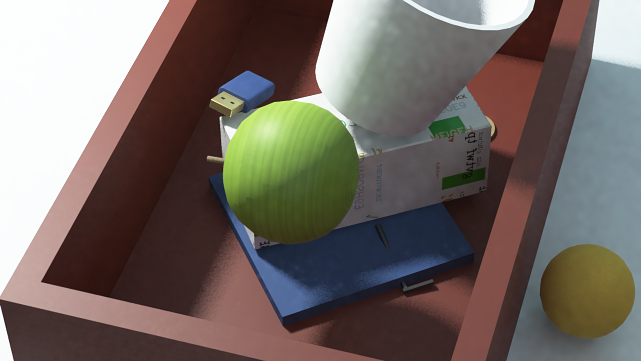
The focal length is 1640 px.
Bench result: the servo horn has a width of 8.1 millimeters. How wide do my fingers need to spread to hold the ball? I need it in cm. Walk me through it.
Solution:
Depth ≈ 73.4 cm
Opposite edges: (540, 291), (634, 291)
Size in the image = 634 - 540 = 94 px
Actual size = depth * size in the image / focal length = 73.4 * 94 / 1640 = 4.2 cm
